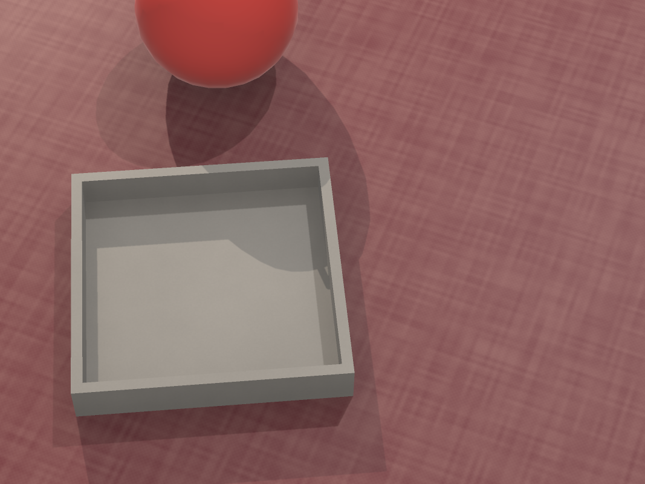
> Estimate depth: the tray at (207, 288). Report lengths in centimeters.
59.4 cm
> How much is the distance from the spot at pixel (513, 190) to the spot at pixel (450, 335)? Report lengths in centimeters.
7.6 cm
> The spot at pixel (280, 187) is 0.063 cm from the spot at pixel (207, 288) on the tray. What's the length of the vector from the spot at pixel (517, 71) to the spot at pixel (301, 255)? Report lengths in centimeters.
13.7 cm
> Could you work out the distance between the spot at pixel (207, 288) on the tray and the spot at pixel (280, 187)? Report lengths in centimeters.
0.063 cm can't be right. It looks like about 5.6 cm.
